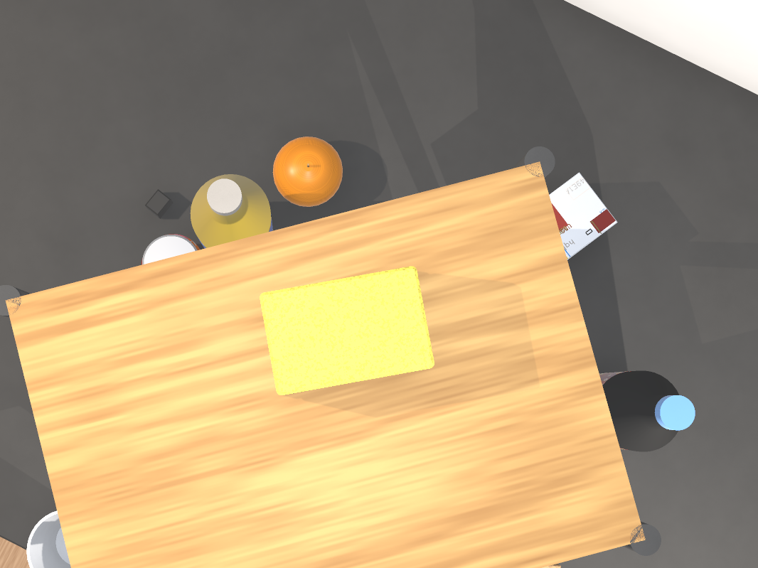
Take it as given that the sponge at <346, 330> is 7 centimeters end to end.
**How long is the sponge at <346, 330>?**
7 centimeters

